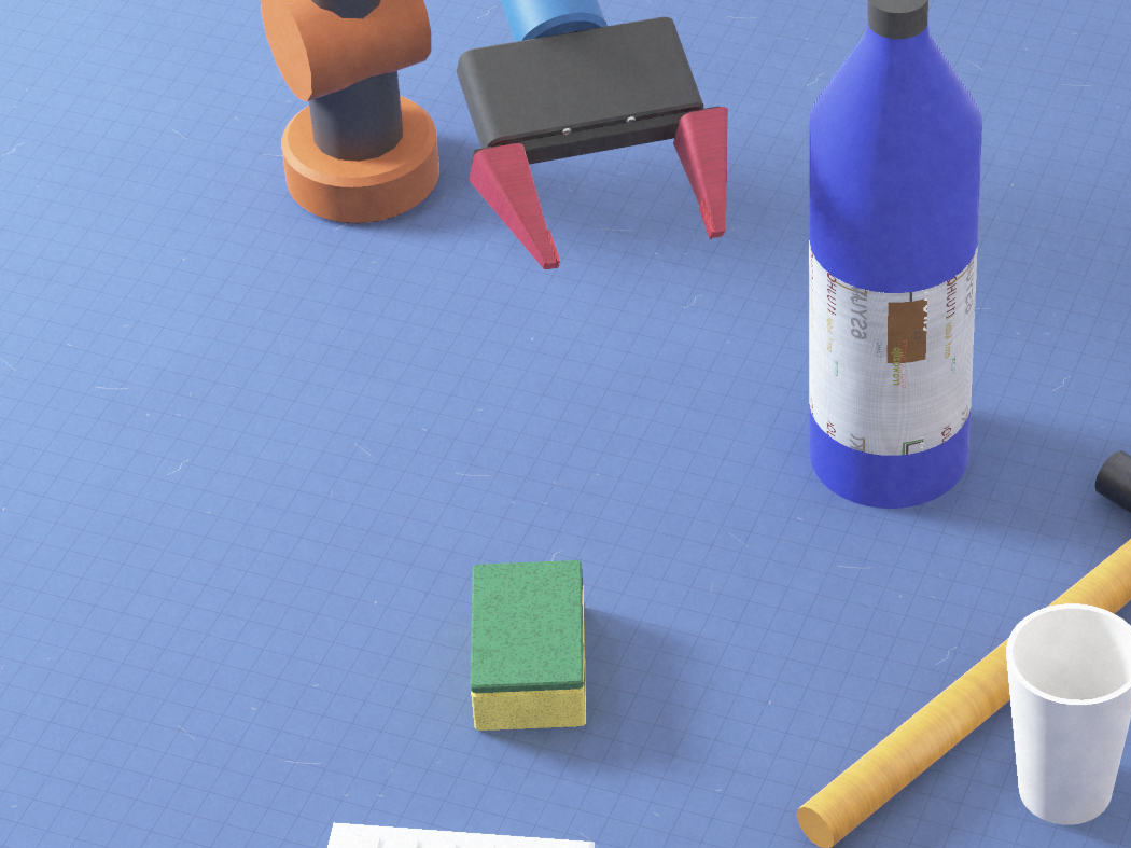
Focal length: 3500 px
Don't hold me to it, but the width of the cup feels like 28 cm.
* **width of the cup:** 6 cm
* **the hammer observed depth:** 182 cm
